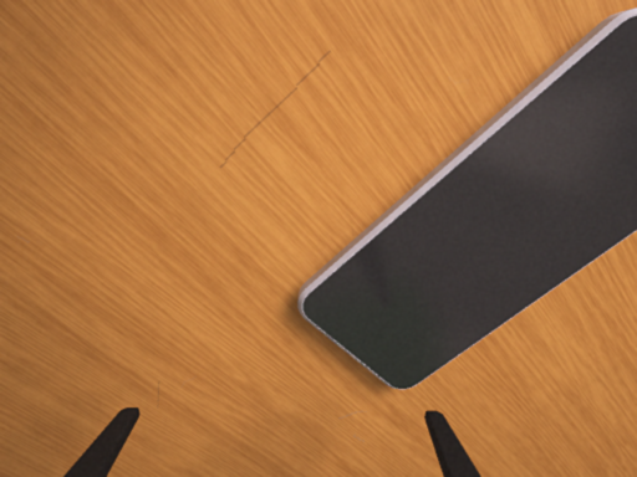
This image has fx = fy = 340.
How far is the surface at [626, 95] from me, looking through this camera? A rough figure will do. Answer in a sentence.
The z-distance from the camera to the surface at [626, 95] is 11 centimeters.
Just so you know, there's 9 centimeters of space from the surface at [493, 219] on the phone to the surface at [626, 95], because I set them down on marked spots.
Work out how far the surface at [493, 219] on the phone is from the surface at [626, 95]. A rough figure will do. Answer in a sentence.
The segment joining the surface at [493, 219] on the phone and the surface at [626, 95] has a length of 9 centimeters.
